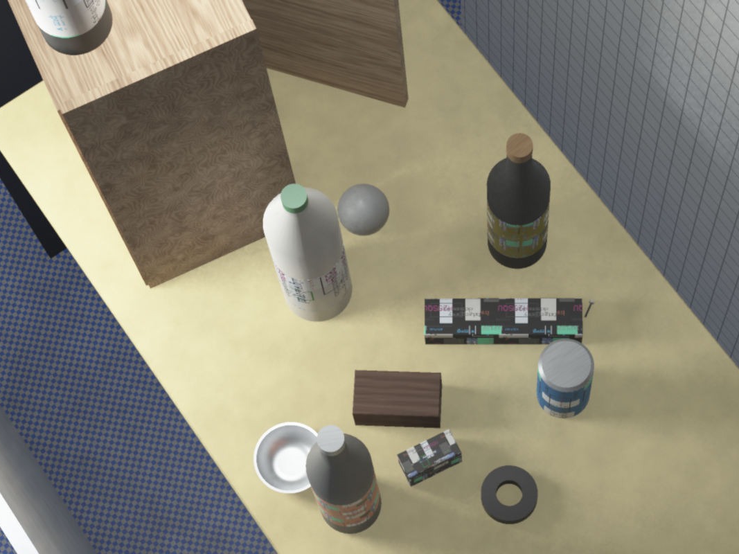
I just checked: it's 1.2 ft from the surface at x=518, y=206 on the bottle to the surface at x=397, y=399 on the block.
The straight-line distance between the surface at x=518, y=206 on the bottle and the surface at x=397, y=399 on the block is 1.2 ft.
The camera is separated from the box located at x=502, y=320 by 10 ft.
